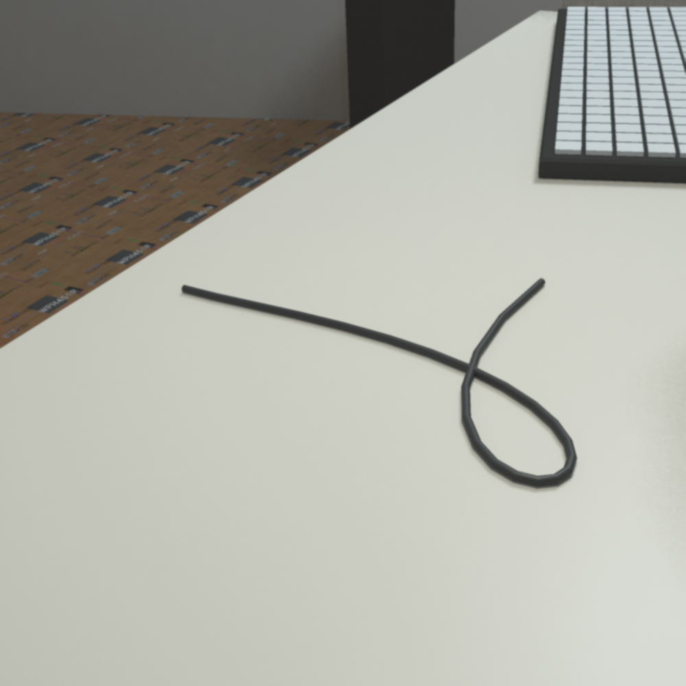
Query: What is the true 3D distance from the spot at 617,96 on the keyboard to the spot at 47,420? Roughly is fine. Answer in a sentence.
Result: I'd say 49 centimetres.
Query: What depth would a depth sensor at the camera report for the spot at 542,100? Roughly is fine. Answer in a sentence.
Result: It's about 81 centimetres away.
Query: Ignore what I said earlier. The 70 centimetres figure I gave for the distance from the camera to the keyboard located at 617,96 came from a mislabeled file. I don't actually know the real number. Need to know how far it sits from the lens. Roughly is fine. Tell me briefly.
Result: Roughly 75 centimetres.
